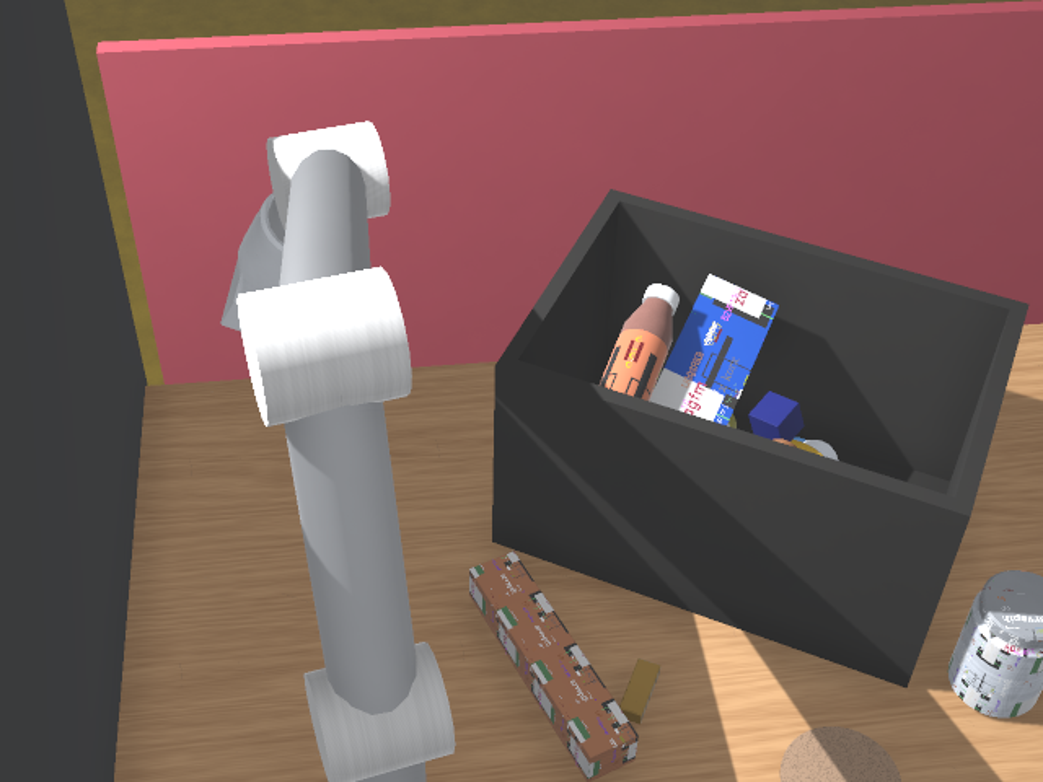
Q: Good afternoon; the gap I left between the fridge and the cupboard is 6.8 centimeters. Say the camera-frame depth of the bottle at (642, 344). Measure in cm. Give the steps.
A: Real size ≈ 4.2 cm
Edge pixels: (620, 330), (667, 349)
Apparent size = √((667 - 620)² + (349 - 330)²) = 51 px
Focal length ≈ 1450 px
Distance = focal length · real size / apparent size = 1450 · 4.2 / 51 = 119.4 cm
